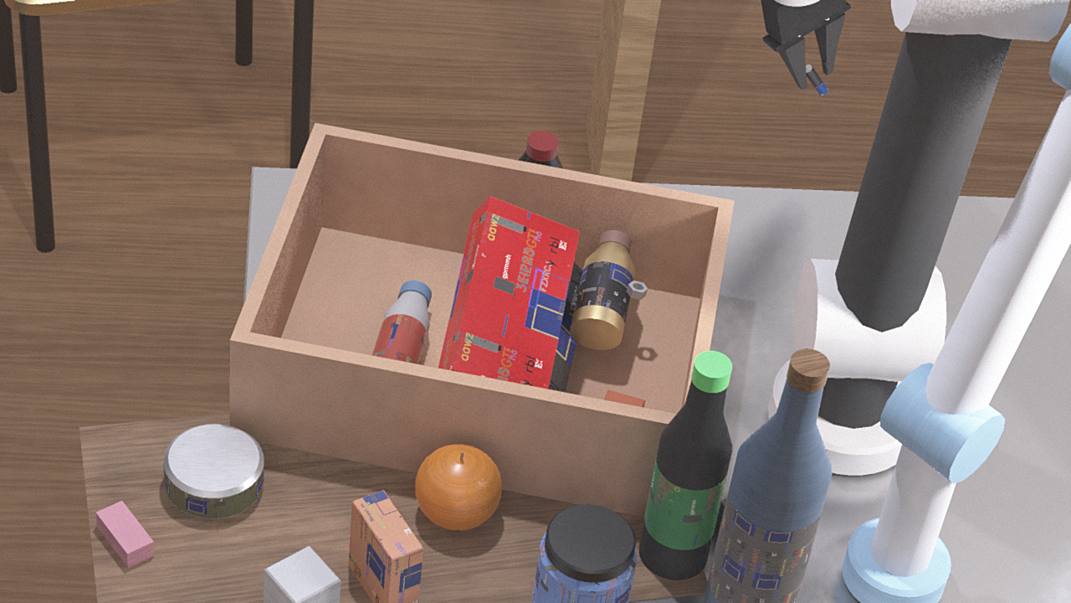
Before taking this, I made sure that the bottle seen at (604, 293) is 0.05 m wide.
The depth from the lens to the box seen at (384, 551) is 2.02 m.
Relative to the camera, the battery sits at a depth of 2.54 m.
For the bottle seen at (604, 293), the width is 0.05 m.
